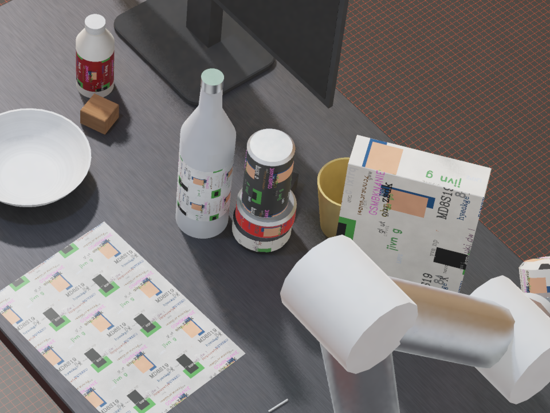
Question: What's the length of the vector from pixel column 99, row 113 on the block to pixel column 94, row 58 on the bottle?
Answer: 0.08 m.

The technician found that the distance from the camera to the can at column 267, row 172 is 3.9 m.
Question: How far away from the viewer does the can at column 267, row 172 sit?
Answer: 3.9 m.

